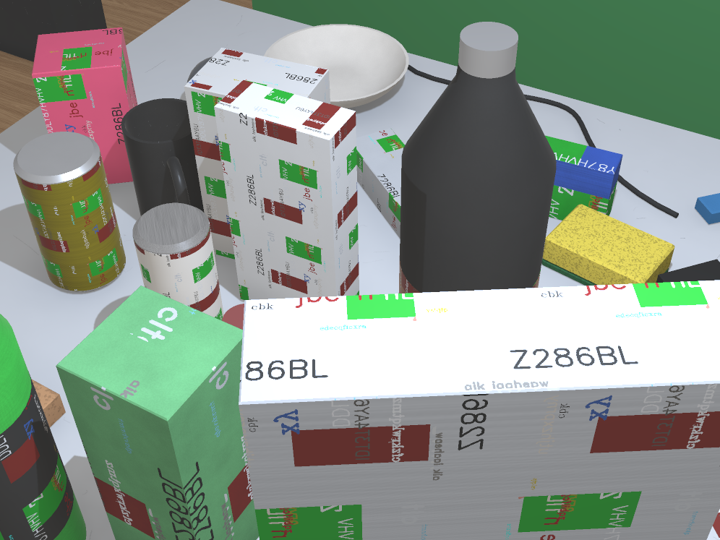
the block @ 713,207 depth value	86.1cm
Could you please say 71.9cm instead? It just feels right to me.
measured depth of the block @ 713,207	86.1cm
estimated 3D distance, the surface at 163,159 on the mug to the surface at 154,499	33.9cm
